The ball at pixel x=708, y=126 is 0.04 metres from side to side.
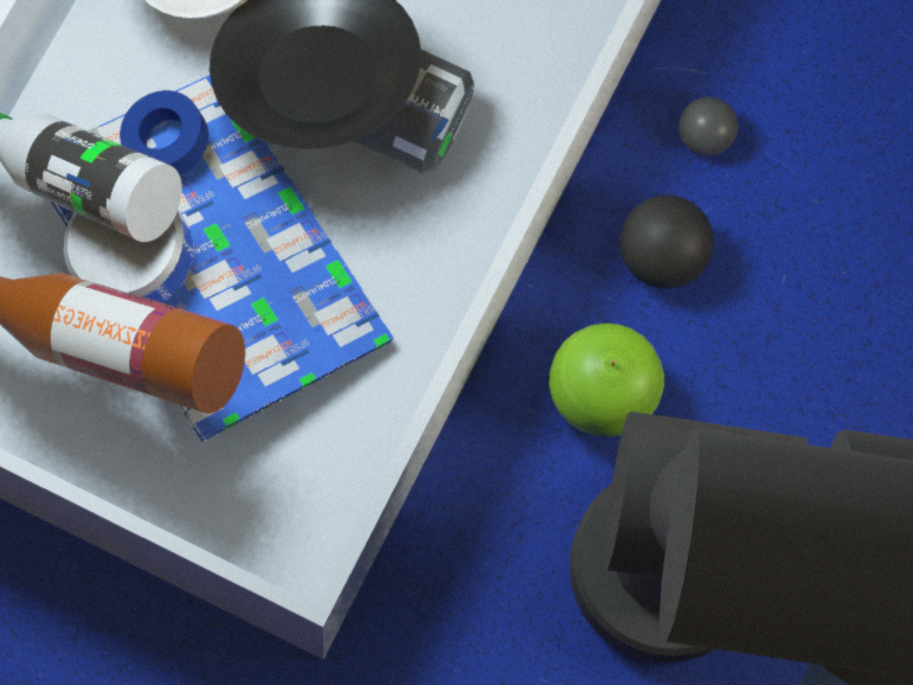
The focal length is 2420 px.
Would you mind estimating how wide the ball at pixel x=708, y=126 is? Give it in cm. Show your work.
True span = 4.0 cm (from the question)
There's nothing to calculate: the width is 4.0 cm.
